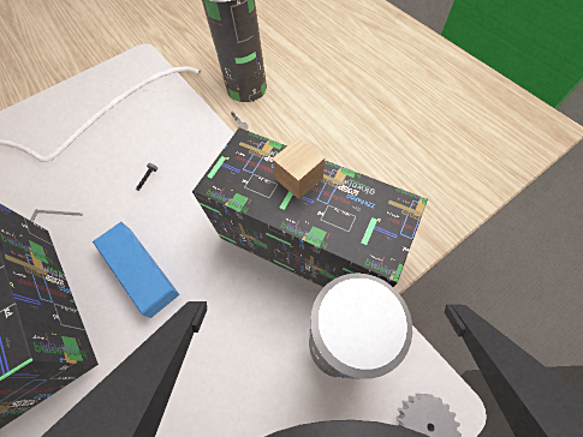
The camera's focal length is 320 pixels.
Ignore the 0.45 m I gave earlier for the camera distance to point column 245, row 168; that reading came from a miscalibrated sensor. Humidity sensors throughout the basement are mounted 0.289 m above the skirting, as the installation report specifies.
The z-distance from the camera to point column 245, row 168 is 0.257 m.
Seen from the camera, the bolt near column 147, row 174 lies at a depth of 0.366 m.
